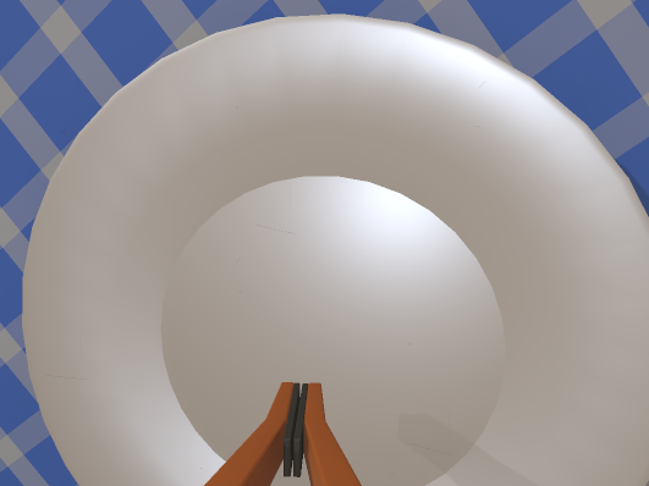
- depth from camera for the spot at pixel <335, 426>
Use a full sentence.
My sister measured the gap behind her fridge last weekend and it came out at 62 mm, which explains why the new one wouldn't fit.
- The camera sees the spot at pixel <335, 426> at a depth of 211 mm.
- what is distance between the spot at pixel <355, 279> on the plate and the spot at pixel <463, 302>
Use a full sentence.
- The direct distance between the spot at pixel <355, 279> on the plate and the spot at pixel <463, 302> works out to 43 mm.
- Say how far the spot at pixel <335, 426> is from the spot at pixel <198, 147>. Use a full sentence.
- Measured point to point, the spot at pixel <335, 426> and the spot at pixel <198, 147> are 127 mm apart.
